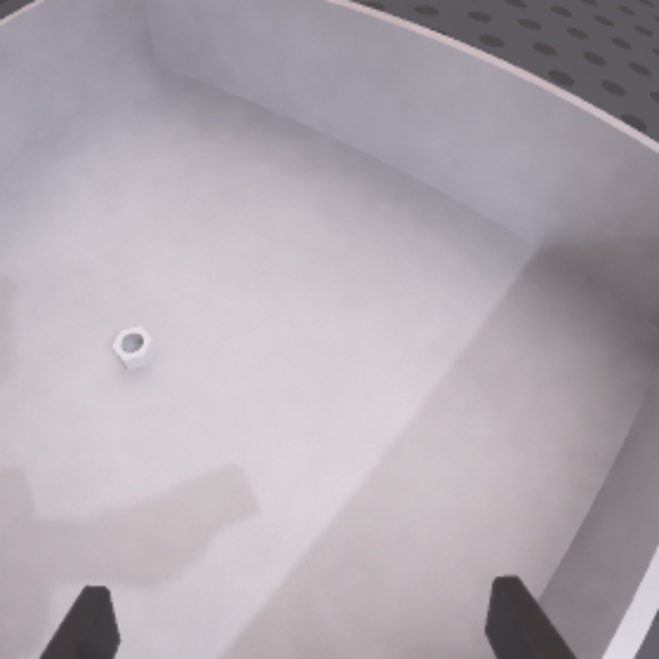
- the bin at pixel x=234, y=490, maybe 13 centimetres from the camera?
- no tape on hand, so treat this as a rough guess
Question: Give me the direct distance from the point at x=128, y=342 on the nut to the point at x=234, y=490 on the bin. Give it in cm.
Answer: roughly 6.9 centimetres

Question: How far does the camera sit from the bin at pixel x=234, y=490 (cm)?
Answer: roughly 18 centimetres

